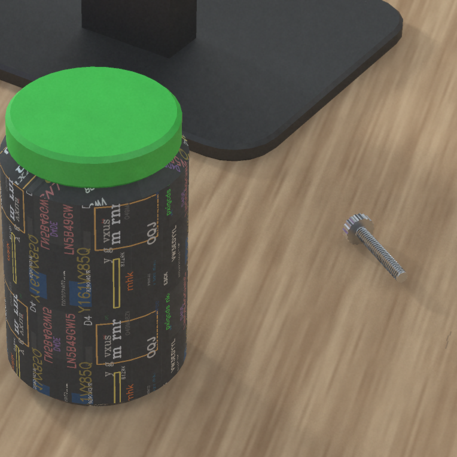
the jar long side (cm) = 14.2
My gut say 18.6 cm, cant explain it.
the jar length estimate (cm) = 14.2
